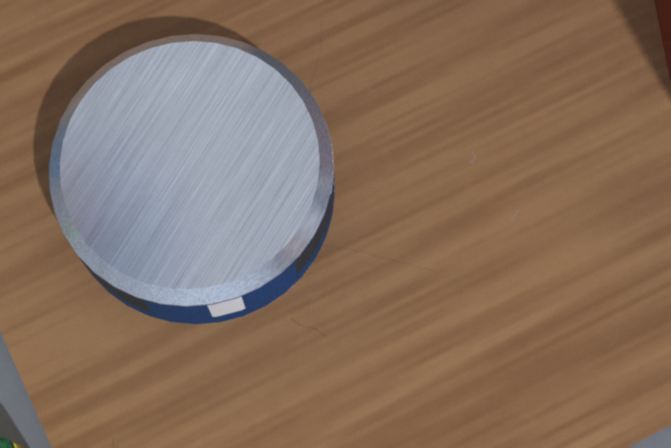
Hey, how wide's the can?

8.4 cm

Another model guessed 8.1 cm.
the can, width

8.4 cm

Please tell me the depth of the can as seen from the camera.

42.2 cm

